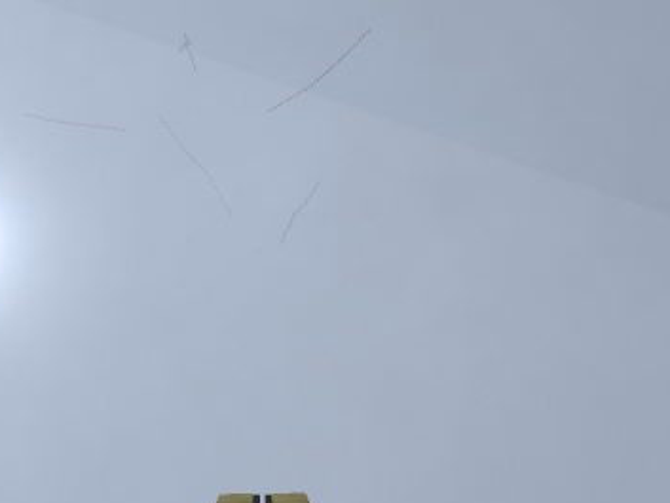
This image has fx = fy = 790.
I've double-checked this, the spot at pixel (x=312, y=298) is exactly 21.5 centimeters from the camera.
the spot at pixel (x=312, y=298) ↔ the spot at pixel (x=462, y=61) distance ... 8.3 centimeters
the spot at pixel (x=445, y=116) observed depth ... 23 centimeters
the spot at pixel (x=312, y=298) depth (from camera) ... 21.5 centimeters
